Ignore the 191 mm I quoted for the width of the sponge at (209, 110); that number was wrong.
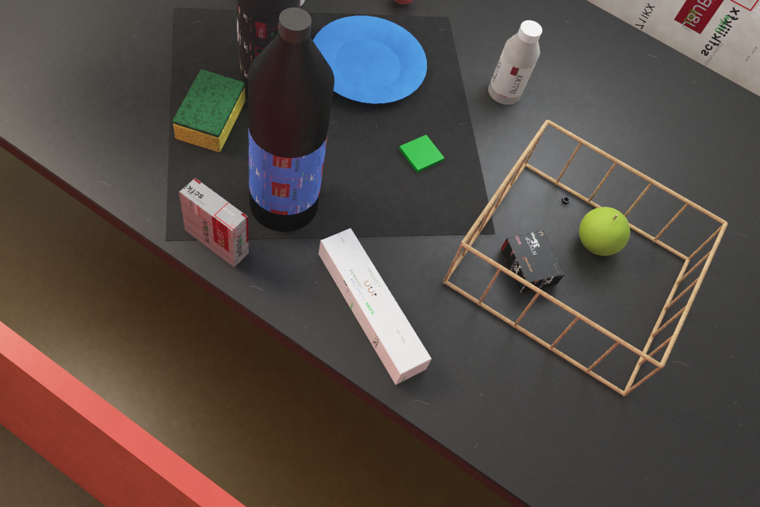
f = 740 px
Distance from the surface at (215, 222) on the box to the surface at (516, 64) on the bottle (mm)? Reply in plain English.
479 mm
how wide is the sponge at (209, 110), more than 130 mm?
no
